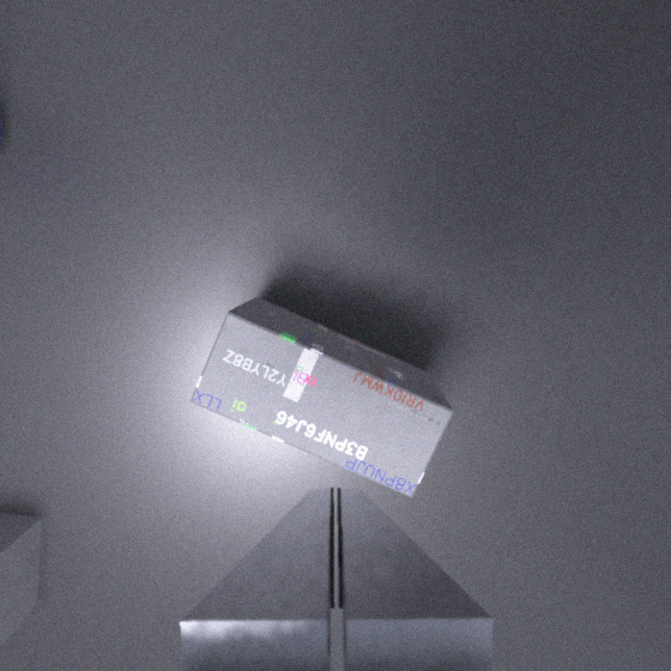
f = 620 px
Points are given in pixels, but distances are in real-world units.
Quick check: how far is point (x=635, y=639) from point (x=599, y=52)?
284 millimetres
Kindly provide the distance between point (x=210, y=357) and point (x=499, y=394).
146 millimetres
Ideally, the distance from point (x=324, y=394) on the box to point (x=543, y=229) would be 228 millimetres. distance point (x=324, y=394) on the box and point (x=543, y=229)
138 millimetres
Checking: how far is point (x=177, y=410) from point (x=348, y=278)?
104 millimetres
